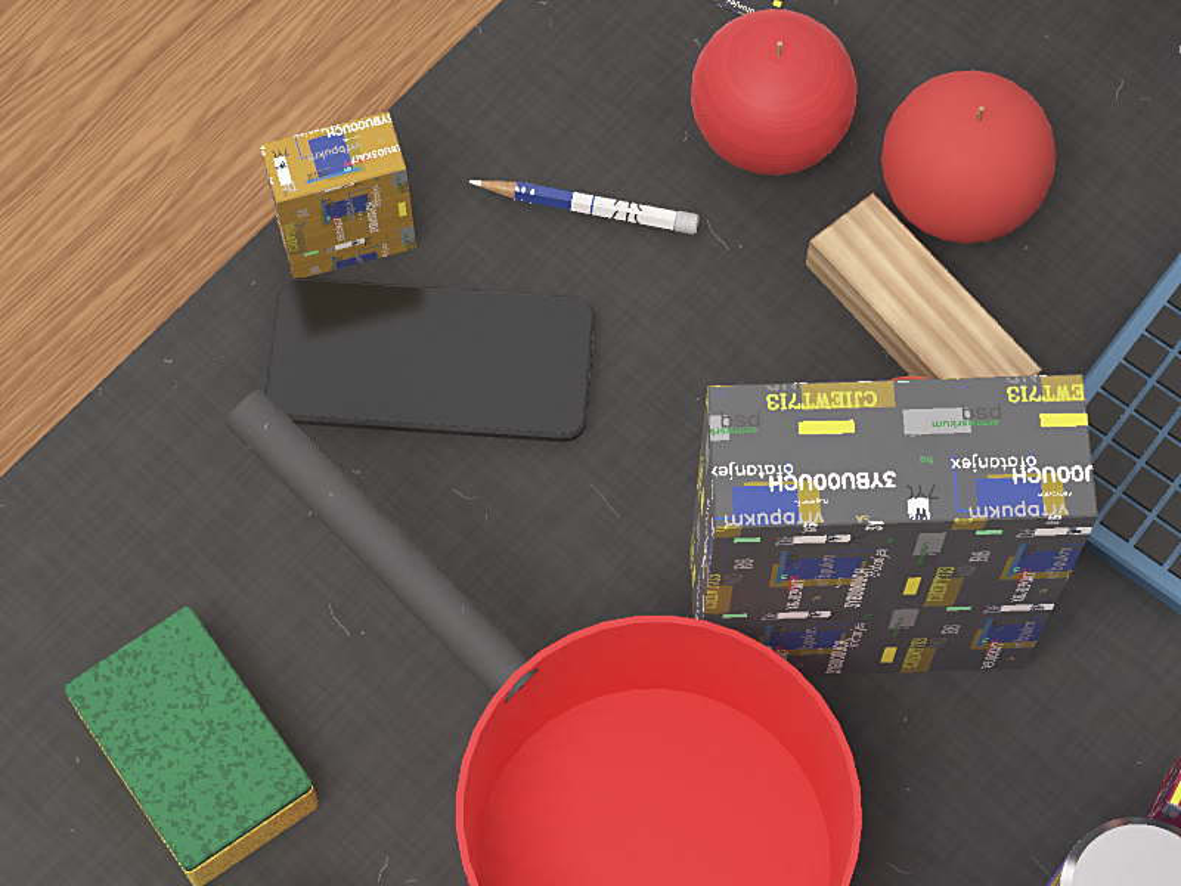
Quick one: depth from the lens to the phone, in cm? 133 centimetres
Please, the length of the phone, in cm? 15 centimetres
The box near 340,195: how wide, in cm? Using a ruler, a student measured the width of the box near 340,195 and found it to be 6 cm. 6 centimetres
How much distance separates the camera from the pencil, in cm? 131 centimetres
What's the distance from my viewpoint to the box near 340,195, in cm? 124 centimetres
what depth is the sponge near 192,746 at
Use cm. 118 centimetres
